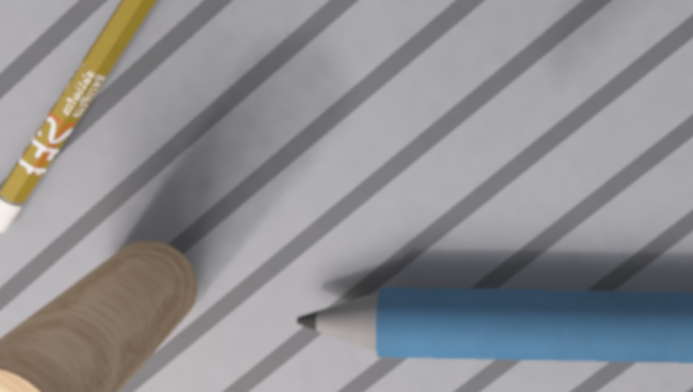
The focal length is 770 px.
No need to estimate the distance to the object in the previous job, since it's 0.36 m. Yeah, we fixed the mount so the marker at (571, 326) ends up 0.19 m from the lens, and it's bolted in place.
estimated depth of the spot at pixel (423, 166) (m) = 0.2
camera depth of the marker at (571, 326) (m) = 0.19
